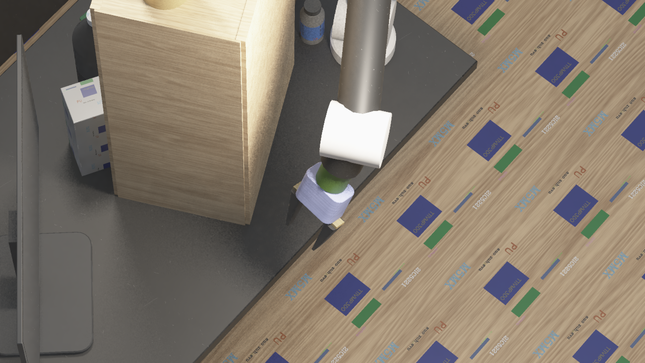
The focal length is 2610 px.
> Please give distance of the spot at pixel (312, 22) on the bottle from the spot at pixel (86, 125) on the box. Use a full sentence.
The 3D distance between the spot at pixel (312, 22) on the bottle and the spot at pixel (86, 125) on the box comes to 0.47 meters.
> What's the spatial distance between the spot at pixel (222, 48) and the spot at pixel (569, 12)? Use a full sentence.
As the crow flies, the spot at pixel (222, 48) to the spot at pixel (569, 12) is 1.59 meters.
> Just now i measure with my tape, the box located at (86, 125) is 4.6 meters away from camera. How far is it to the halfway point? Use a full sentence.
It works out to 2.3 meters.
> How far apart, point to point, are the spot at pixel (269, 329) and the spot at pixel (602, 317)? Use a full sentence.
Going straight from the spot at pixel (269, 329) to the spot at pixel (602, 317) covers 0.69 meters.
